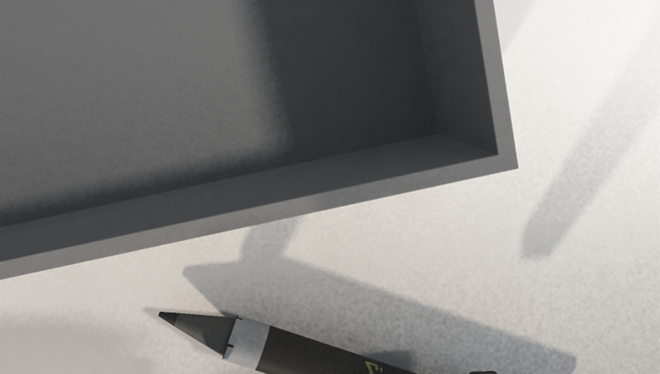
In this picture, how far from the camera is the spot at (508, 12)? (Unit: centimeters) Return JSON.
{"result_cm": 13}

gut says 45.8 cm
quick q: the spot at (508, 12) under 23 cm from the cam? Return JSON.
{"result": true}

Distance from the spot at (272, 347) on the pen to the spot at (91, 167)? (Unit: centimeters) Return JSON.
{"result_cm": 5.9}

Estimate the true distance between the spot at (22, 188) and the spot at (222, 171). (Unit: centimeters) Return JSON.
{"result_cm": 4.6}

